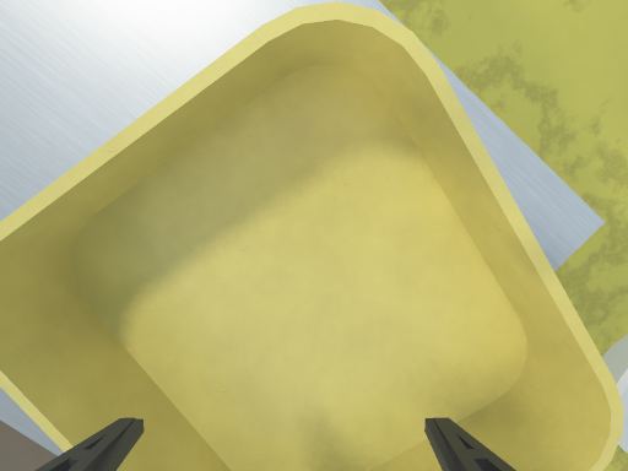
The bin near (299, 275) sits 0.22 m from the camera.
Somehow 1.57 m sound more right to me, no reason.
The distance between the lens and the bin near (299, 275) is 0.22 m.
